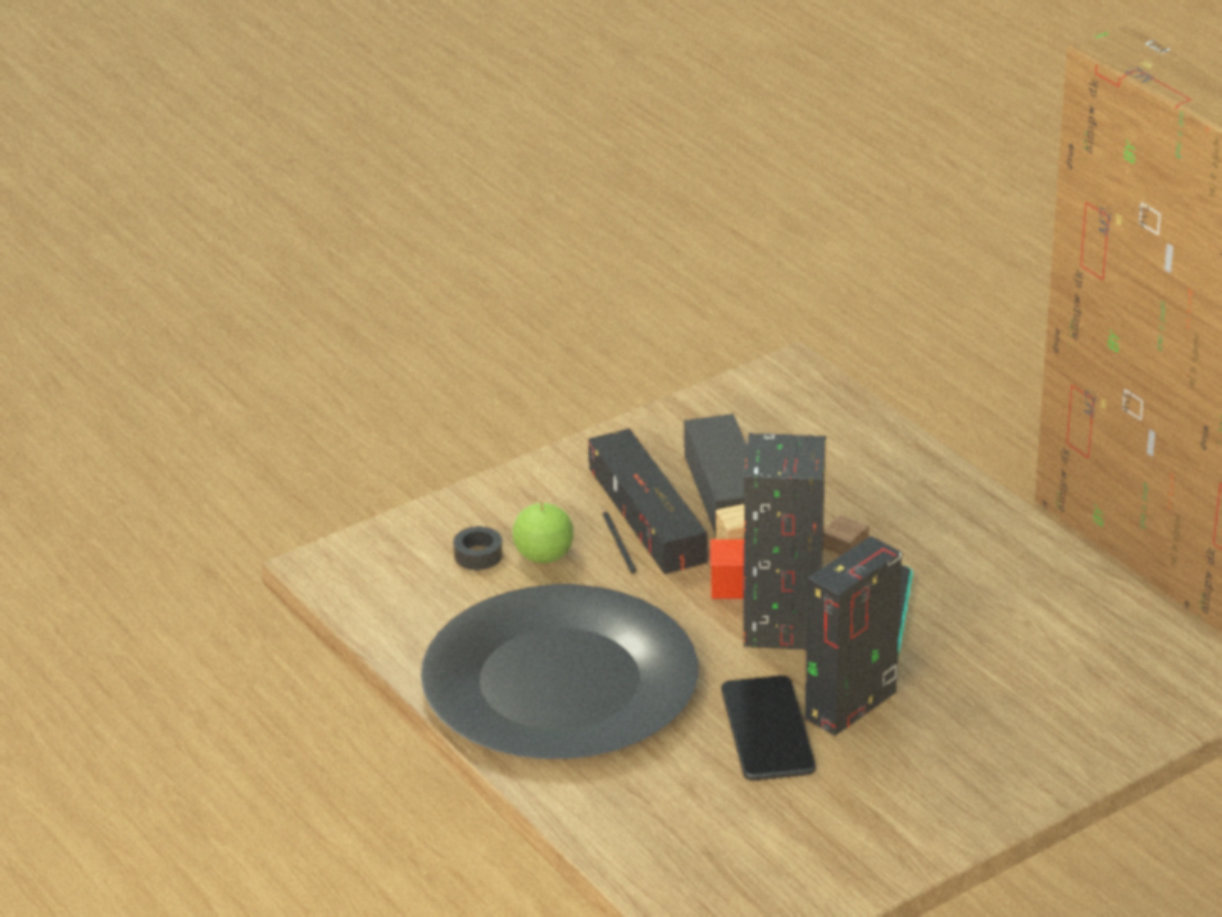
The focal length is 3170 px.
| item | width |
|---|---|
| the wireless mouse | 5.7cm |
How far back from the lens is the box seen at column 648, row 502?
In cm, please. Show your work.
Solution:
Real size: about 5.9 cm
Endpoints: (623, 518), (671, 484)
Size in pixels = sqrt((671 - 623)^2 + (518 - 484)^2) = 59 px
Distance from the camera = focal length * real size / size in pixels = 3170 * 5.9 / 59 = 317.0 cm
